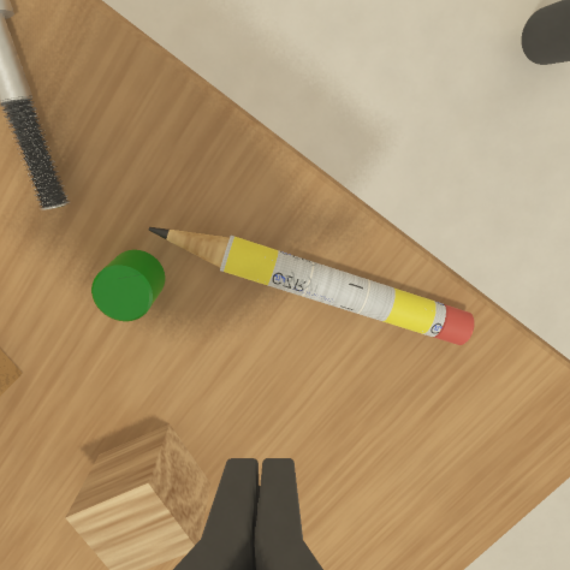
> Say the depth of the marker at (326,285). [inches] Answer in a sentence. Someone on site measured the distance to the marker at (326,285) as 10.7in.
It's 10.7in.
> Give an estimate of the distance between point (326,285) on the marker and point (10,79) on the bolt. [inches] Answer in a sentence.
I get 7.1in.
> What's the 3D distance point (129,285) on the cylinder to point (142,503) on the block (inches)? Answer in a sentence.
I get 4.9in.
